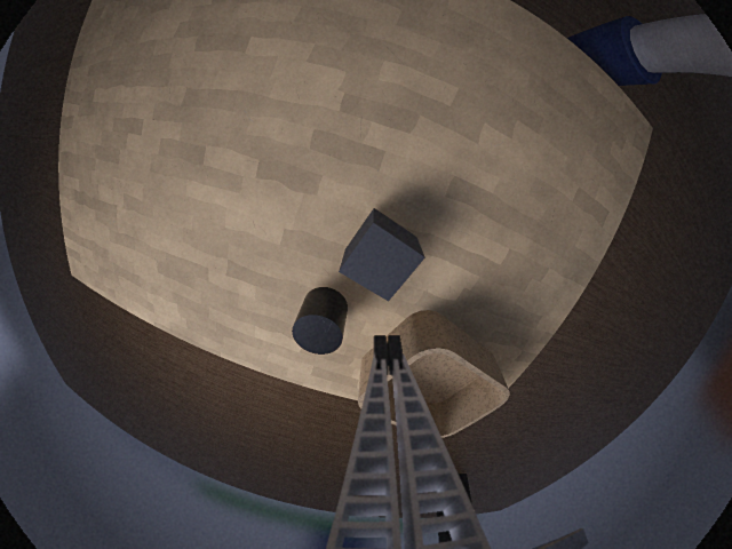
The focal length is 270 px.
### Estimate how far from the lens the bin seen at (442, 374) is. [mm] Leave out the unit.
330

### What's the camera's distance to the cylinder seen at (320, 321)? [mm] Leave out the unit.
236

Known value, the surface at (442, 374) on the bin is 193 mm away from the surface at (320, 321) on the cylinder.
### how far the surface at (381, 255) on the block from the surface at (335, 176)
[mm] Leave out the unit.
84

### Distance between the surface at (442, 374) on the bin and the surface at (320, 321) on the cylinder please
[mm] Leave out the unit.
193

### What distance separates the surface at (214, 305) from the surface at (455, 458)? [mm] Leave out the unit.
2396

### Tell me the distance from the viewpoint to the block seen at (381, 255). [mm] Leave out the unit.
205

